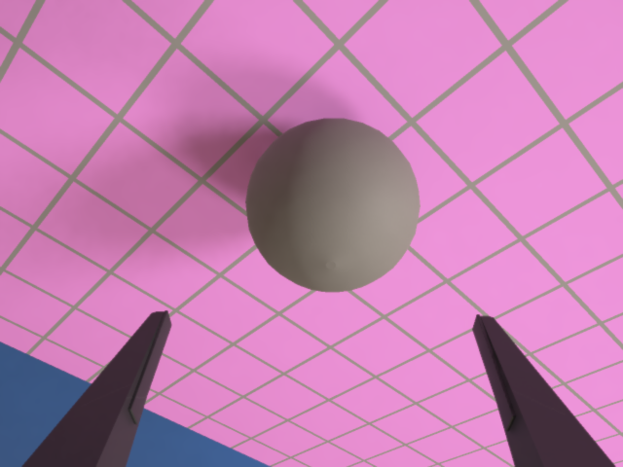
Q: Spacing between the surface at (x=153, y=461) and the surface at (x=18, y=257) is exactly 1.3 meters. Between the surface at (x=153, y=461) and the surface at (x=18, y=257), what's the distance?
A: 1.3 meters
